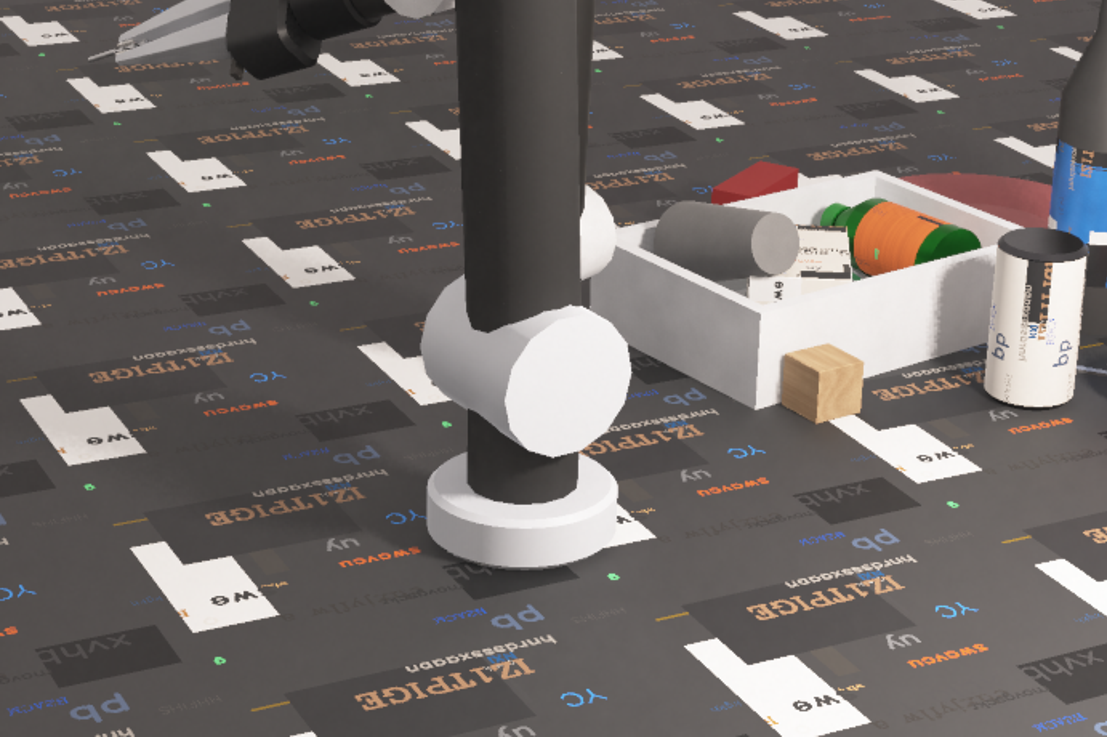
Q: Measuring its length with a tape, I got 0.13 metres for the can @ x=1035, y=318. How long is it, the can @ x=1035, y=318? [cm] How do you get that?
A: True span = 13.0 cm (your figure)
There's nothing to calculate: the length is 13.0 cm.
